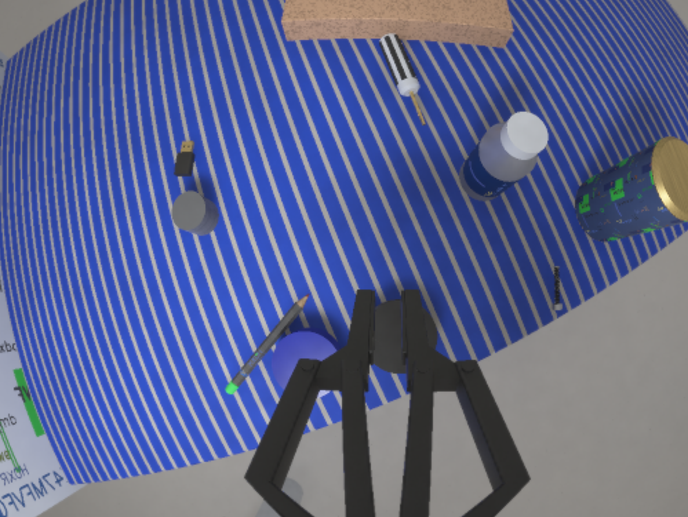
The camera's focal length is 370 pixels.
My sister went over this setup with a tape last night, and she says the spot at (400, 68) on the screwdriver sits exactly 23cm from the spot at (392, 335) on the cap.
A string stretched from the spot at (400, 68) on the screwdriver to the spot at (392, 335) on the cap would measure 23cm.
